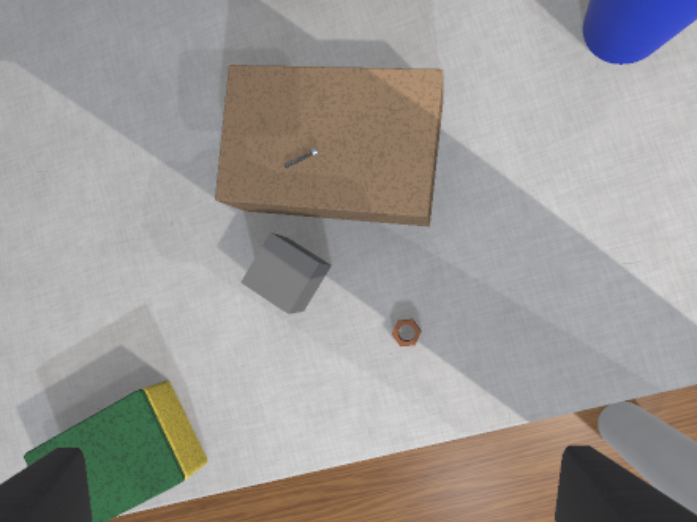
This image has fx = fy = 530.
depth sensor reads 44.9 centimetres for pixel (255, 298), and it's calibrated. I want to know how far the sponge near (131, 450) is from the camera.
Around 41 centimetres
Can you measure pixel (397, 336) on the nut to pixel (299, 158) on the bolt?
Around 15.6 centimetres
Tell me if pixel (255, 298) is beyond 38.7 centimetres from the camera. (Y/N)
Y
